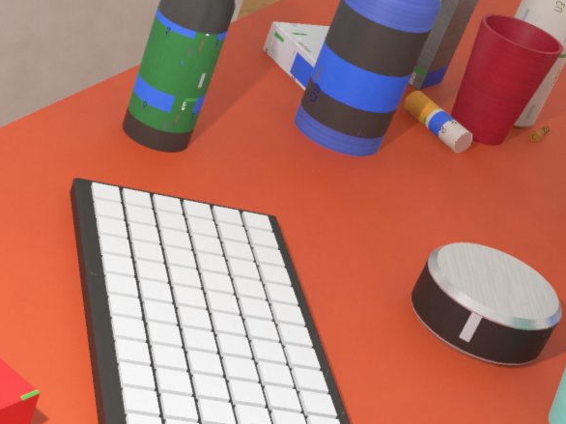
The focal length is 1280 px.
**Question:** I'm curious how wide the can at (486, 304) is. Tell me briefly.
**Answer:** I'd estimate 8.3 centimeters.

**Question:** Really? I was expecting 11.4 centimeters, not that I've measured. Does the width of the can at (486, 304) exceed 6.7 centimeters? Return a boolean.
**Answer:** True

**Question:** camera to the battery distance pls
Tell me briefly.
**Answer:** Roughly 99.8 centimeters.

